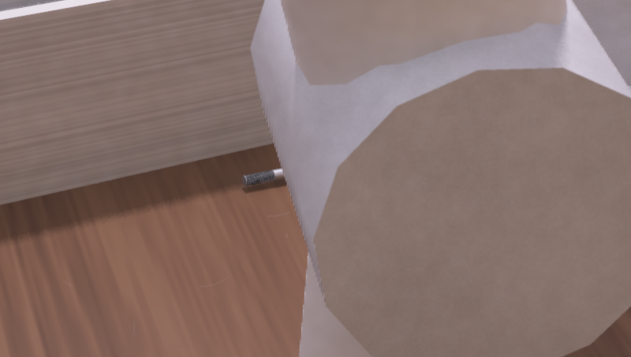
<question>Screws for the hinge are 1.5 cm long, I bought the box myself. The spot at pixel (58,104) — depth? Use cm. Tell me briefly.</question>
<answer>It's roughly 81 cm from the lens.</answer>
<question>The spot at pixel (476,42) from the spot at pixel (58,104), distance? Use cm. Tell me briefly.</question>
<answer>Around 39.3 cm.</answer>
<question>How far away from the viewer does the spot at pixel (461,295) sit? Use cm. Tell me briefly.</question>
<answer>I'd say 46.4 cm.</answer>
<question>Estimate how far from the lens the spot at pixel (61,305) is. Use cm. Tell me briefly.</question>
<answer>It's roughly 76.1 cm from the lens.</answer>
